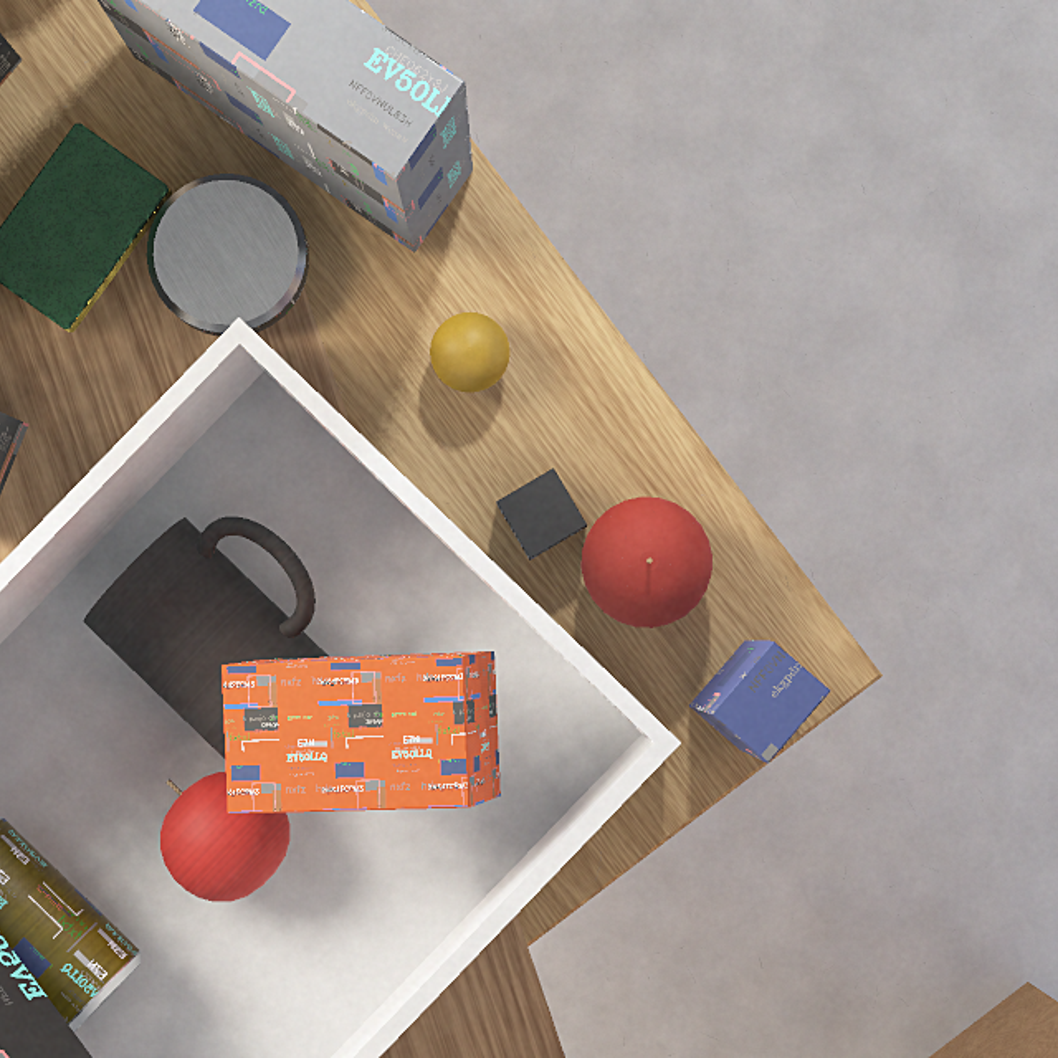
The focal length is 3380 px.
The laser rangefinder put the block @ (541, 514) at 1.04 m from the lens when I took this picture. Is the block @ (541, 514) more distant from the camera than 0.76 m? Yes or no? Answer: Yes
